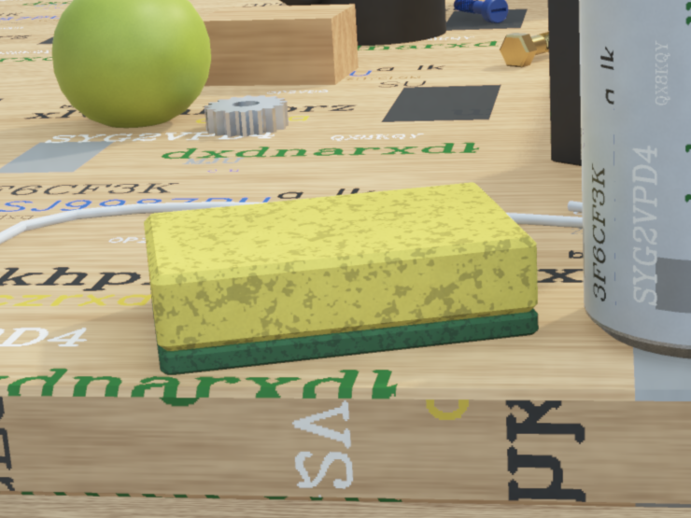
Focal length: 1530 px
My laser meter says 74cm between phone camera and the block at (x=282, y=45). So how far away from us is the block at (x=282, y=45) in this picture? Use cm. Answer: That's 74cm.
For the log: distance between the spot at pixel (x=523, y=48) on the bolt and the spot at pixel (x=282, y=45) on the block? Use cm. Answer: Straight line: 11.8cm.
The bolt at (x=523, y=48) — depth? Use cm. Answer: That's 74.9cm.
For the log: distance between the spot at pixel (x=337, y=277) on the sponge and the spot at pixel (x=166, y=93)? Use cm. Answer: Straight line: 28.5cm.
